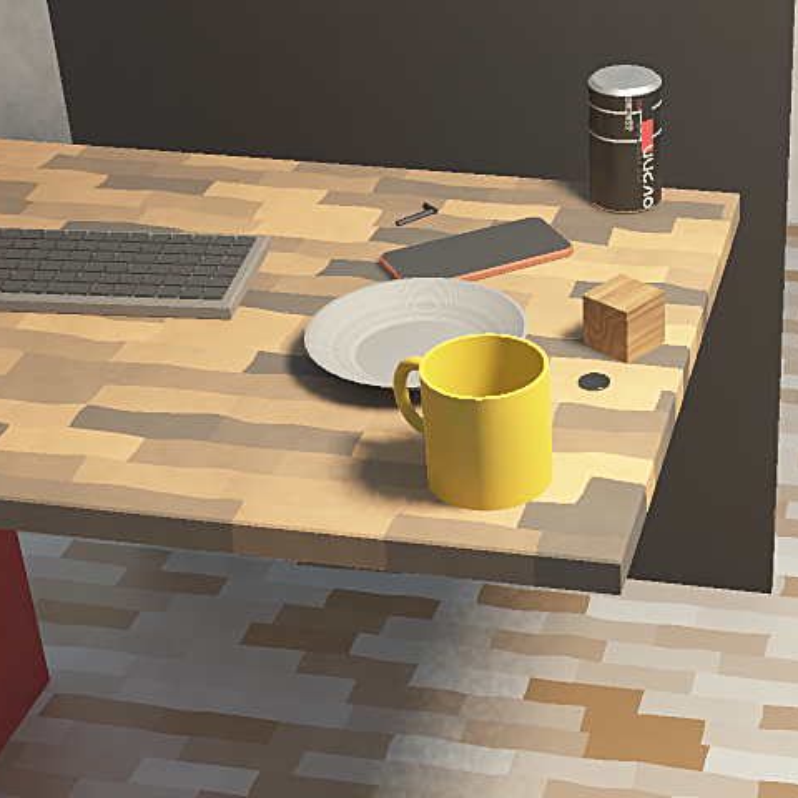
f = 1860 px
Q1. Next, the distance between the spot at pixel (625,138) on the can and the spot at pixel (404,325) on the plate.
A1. 0.28 m.

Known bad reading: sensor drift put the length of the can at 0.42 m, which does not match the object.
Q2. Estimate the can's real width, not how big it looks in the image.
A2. 0.06 m.

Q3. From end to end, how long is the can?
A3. 0.13 m.

